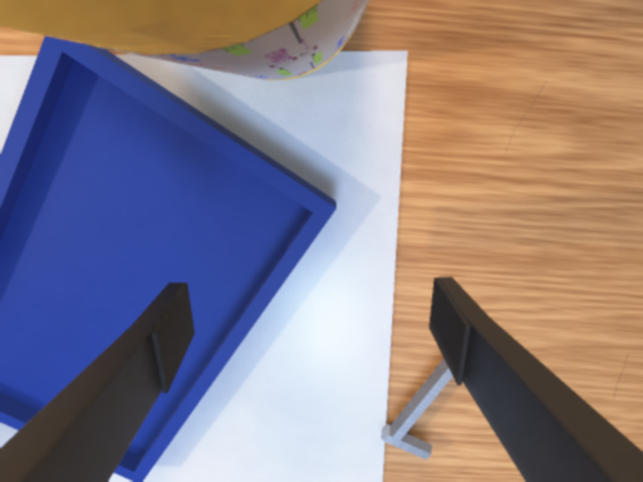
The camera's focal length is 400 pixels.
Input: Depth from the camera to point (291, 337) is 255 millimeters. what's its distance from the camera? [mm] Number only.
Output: 255
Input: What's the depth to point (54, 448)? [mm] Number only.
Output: 86
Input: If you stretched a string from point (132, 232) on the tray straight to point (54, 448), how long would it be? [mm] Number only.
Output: 158
